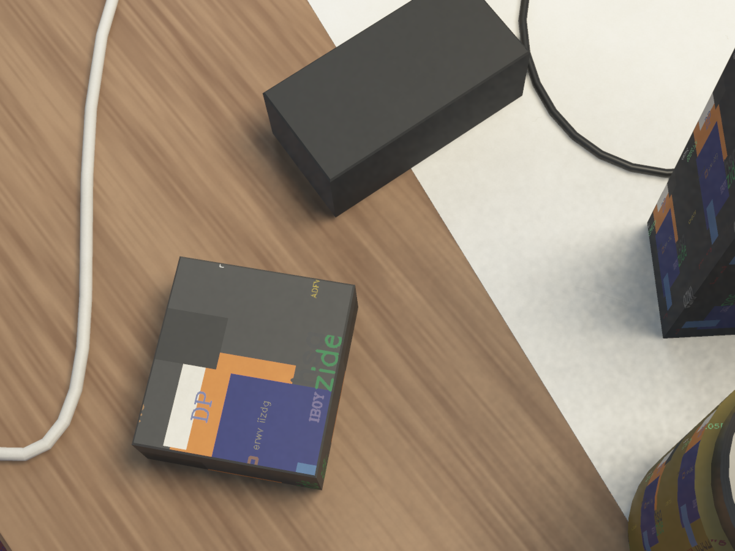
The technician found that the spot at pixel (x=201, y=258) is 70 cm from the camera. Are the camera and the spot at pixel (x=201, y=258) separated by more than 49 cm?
yes
